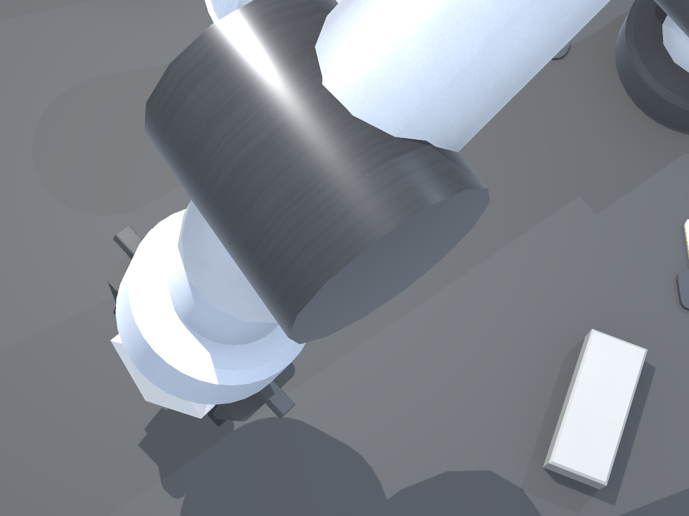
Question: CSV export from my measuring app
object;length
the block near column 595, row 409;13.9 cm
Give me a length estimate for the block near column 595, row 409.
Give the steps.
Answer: Real span: about 13.9 cm (given)
Answer: 13.9 cm
